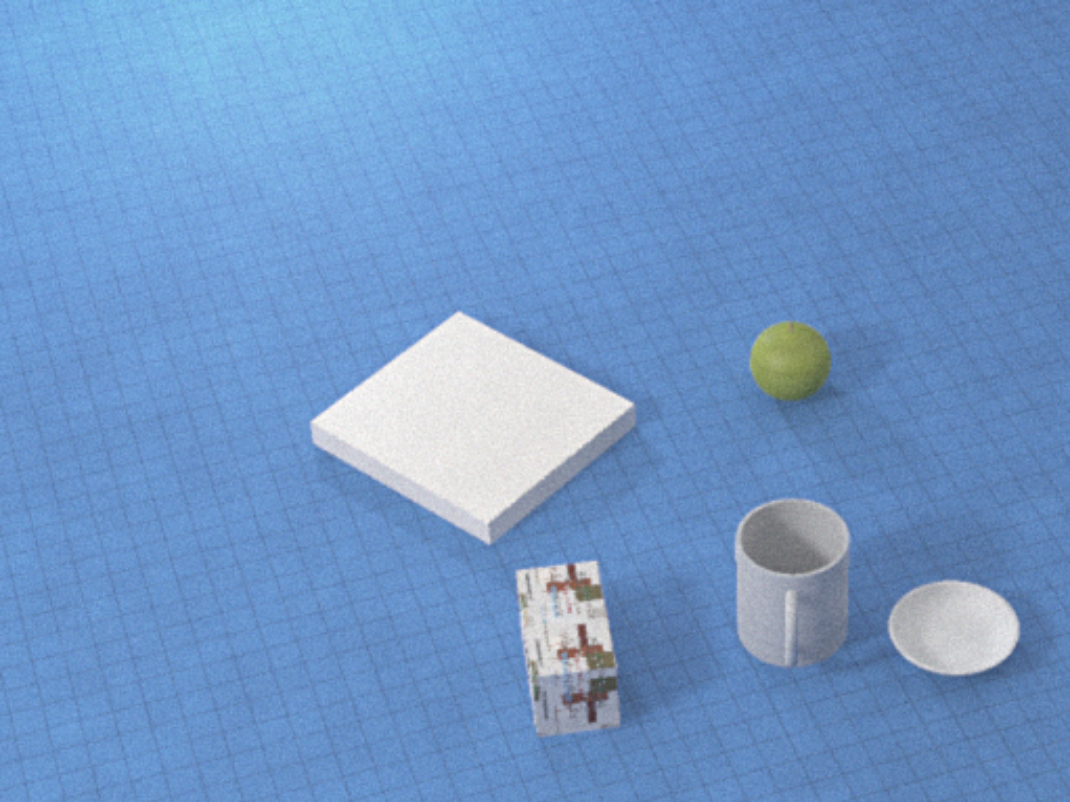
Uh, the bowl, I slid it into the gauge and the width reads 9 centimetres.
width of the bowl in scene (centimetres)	9
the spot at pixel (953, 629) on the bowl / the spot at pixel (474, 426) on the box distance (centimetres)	41
